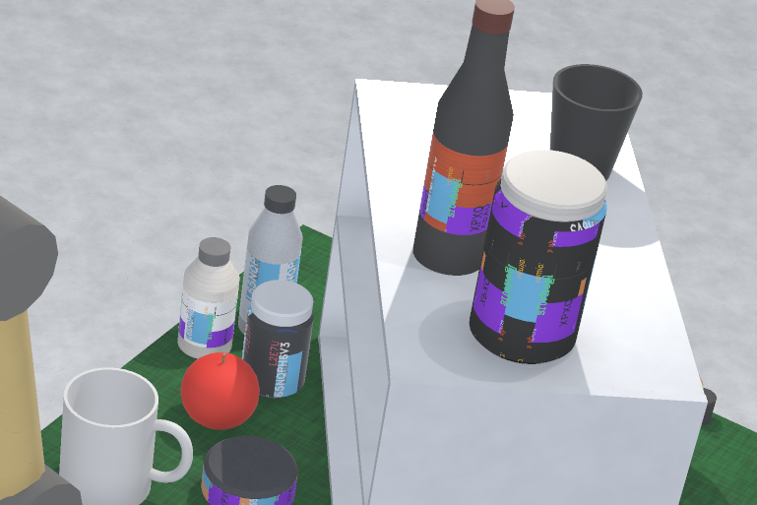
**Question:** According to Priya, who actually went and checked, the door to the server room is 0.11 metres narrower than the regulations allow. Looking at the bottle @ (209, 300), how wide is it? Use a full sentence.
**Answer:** The span of the bottle @ (209, 300) from edge to edge is 0.05 metres.

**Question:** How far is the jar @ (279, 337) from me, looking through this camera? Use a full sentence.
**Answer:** Measured from the camera, the jar @ (279, 337) is 2.06 metres away.

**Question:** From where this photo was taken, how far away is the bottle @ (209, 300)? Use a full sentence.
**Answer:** The bottle @ (209, 300) is at a depth of 2.1 metres.

